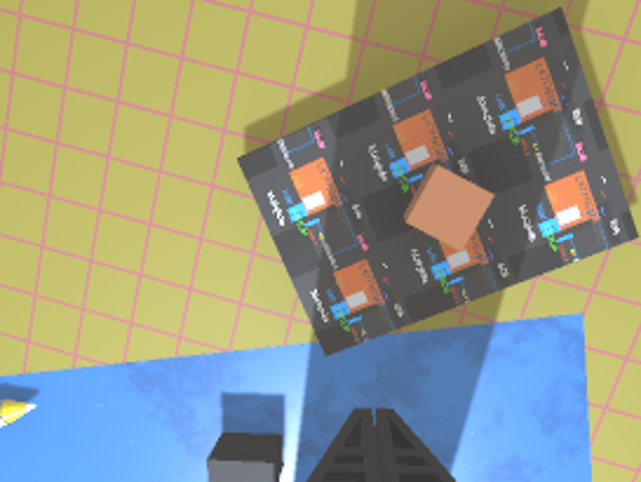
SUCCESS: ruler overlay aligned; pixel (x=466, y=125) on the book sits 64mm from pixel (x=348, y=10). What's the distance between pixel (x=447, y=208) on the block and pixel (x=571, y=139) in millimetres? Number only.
56
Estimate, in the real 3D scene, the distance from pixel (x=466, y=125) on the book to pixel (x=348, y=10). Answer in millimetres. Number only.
64
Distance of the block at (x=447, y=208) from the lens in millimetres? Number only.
208
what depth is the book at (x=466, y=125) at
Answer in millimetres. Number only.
225
